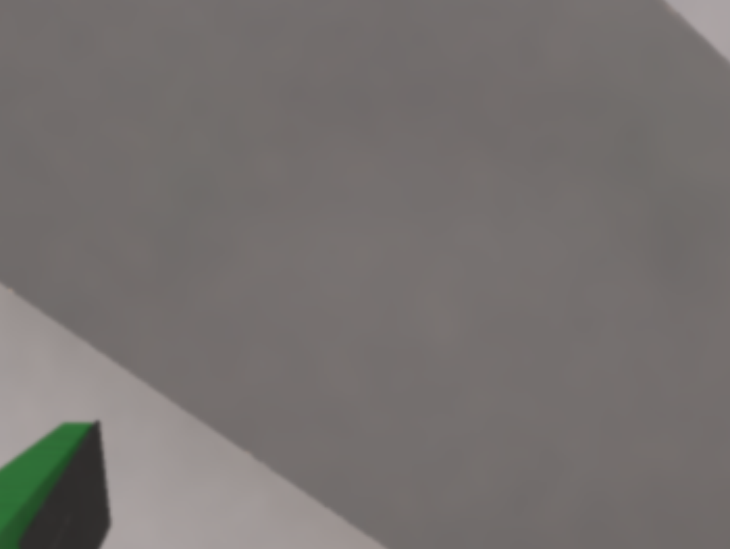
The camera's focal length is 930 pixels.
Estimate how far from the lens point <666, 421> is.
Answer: 15.3 cm
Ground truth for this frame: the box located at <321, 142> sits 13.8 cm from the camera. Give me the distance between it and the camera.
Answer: 13.8 cm
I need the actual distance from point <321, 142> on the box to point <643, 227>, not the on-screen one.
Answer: 5.1 cm
